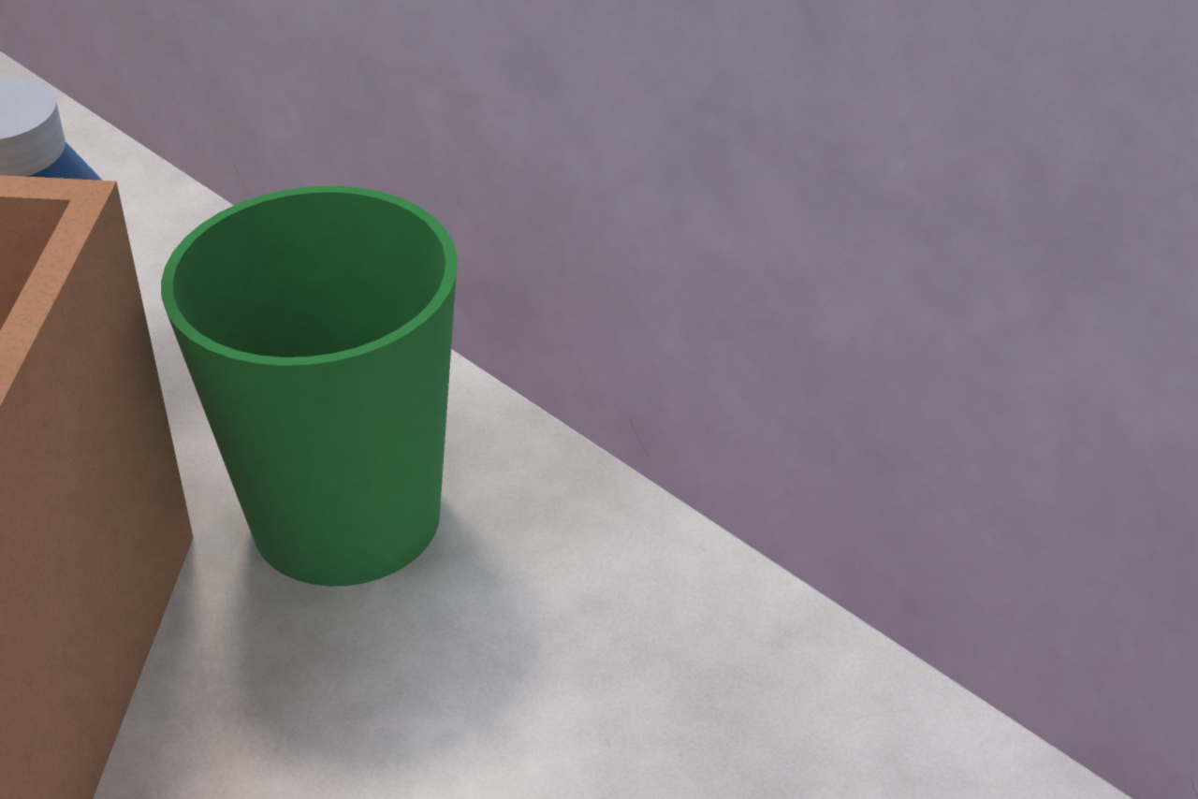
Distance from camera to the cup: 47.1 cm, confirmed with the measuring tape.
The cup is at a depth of 47.1 cm.
